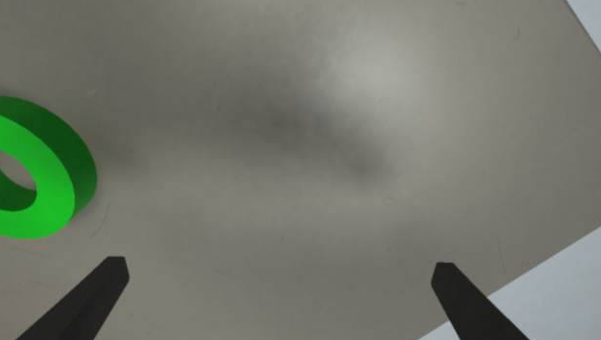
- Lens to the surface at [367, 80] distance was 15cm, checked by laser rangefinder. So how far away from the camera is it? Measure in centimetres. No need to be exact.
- Using the given value, 15cm.
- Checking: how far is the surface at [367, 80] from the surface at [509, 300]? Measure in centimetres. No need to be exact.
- It comes to 182cm.
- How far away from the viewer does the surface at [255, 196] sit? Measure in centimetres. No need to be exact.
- The camera is 17cm from the surface at [255, 196].
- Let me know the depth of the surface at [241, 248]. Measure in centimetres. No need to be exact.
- 19cm from the camera.
